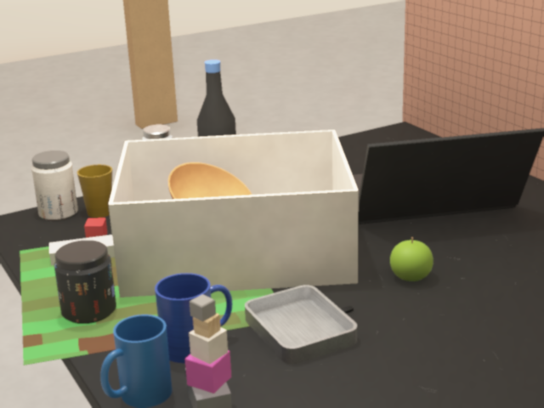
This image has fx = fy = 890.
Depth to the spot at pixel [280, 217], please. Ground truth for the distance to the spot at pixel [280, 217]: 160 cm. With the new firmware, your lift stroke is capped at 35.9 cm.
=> 160 cm
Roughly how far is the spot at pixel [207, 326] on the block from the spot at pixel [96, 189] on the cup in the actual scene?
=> 76.6 cm
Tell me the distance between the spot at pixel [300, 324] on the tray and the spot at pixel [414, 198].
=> 47.1 cm
